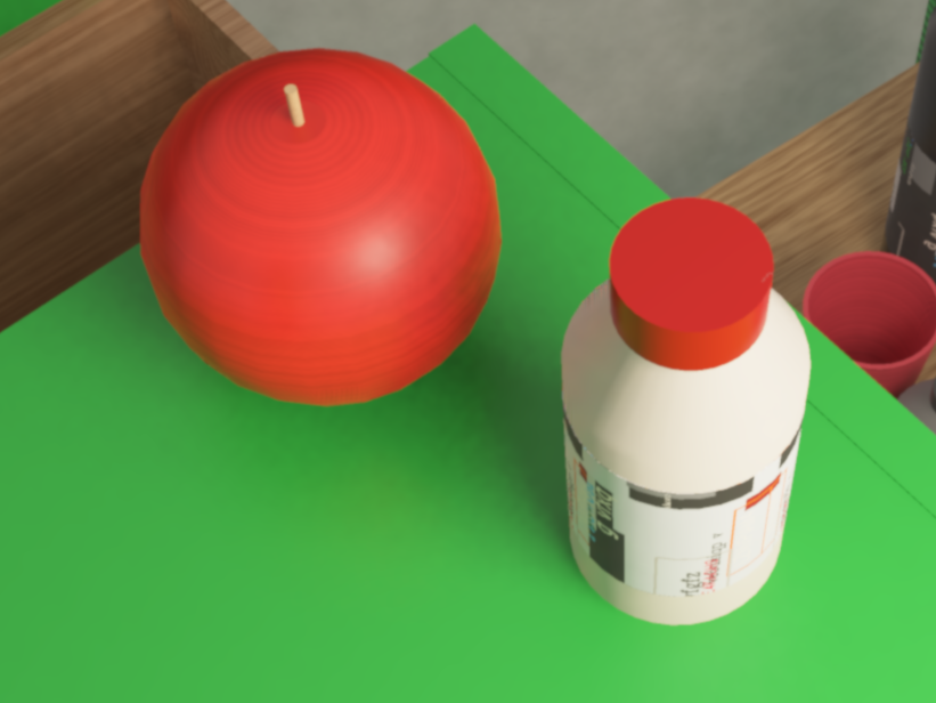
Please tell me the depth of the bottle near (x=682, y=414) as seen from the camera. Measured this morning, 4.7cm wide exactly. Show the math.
Actual span ≈ 4.7 cm, as given
Edges: (563, 410), (803, 410)
Apparent span = 803 - 563 = 240 px
Focal length ≈ 1840 px
Distance from the camera = focal length * actual span / apparent span = 1840 * 4.7 / 240 = 36.0 cm
